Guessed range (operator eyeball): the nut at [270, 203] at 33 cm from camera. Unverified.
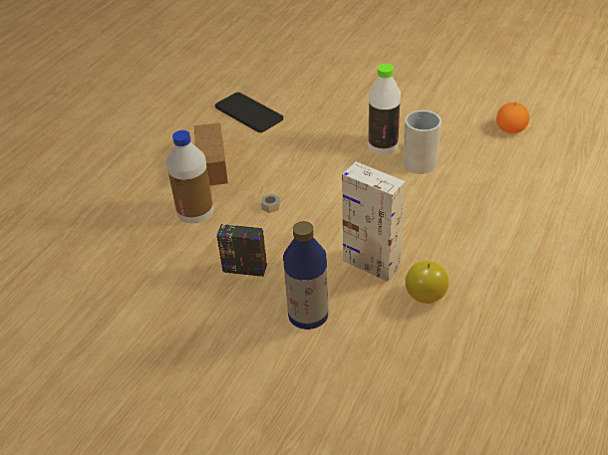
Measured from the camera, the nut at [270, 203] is 142 cm away.
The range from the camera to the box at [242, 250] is 127 cm.
